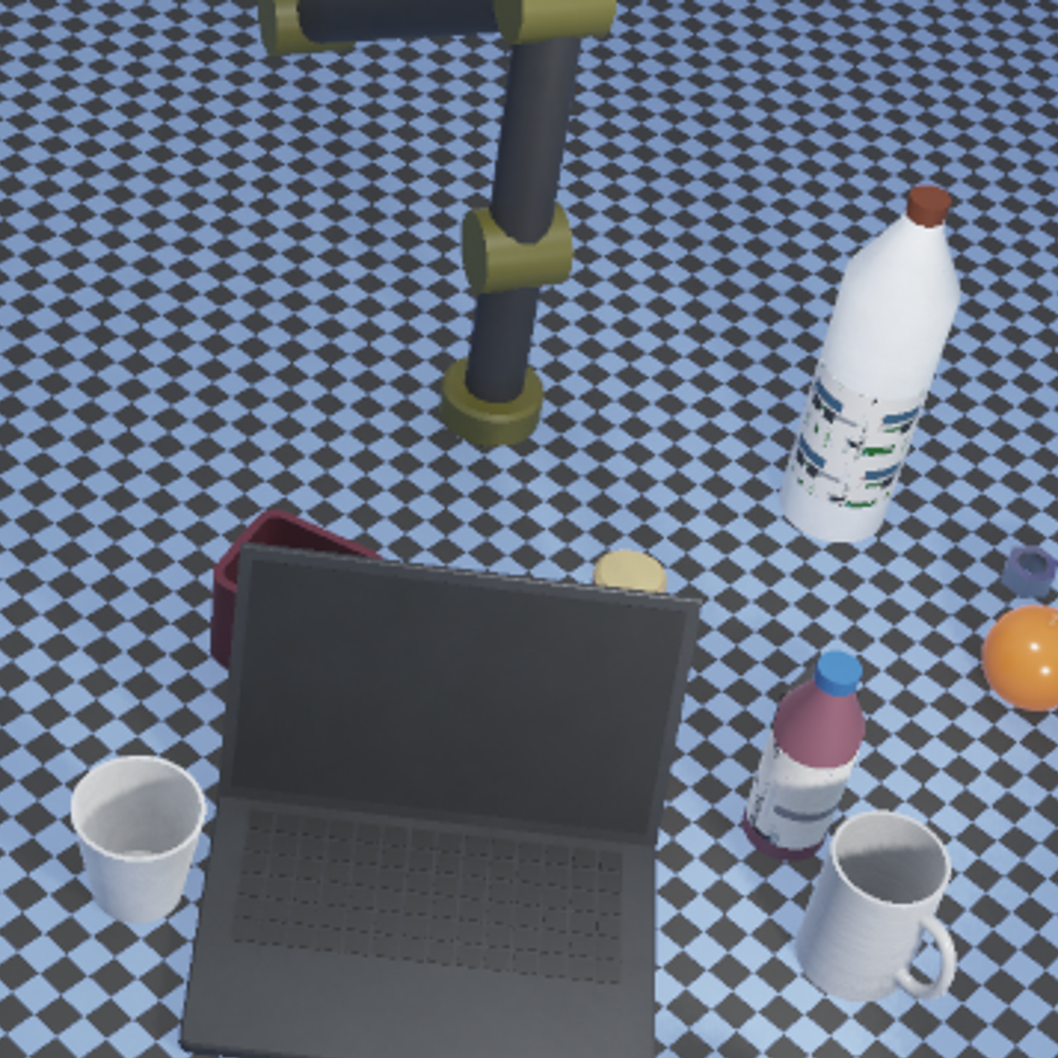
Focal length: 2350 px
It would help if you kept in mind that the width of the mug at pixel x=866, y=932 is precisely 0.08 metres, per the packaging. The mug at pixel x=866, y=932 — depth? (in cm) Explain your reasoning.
True size ≈ 8.0 cm (from the question)
Opposite edges: (807, 906), (935, 906)
Size in pixels = 935 − 807 = 128 px
Depth = focal length × true size / size in pixels = 2350 × 8.0 / 128 = 146.9 cm
